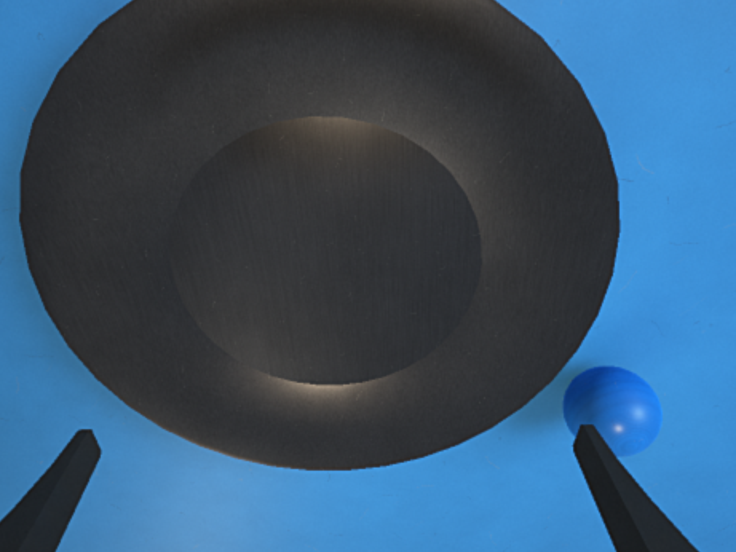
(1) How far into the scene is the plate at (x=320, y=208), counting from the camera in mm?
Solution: 182 millimeters
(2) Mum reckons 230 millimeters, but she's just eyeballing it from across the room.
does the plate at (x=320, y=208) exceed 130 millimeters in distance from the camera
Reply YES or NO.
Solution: YES
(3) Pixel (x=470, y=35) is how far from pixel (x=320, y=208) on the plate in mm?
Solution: 75 millimeters
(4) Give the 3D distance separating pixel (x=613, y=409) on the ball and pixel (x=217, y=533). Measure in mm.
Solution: 240 millimeters
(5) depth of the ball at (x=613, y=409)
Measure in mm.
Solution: 204 millimeters
